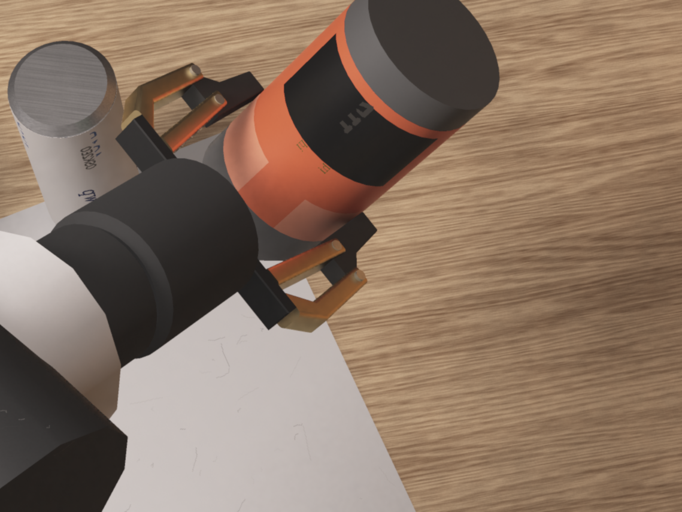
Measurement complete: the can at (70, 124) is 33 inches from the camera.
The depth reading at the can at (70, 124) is 33 inches.
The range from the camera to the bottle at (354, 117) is 26.1 inches.
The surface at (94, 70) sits 33.4 inches from the camera.
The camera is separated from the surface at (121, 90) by 39.3 inches.
